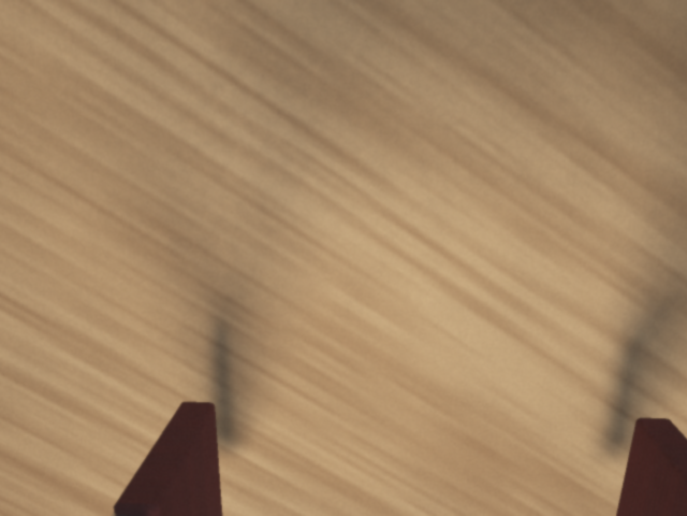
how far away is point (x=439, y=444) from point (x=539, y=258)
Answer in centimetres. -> 4.4
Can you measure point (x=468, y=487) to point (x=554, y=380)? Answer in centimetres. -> 3
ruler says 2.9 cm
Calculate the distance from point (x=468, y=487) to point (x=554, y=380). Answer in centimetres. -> 2.9
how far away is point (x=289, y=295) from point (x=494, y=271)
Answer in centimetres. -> 3.8
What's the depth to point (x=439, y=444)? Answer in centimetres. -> 10.1
